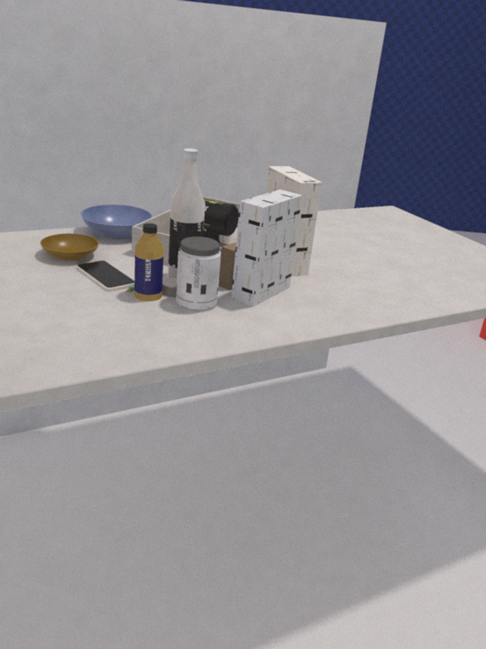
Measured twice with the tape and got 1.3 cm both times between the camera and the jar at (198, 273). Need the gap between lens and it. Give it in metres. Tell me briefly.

It looks closer to 1.3 metres, so I'd double-check that 1.3 cm.

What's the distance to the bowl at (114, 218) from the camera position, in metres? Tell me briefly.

The depth is 1.79 metres.

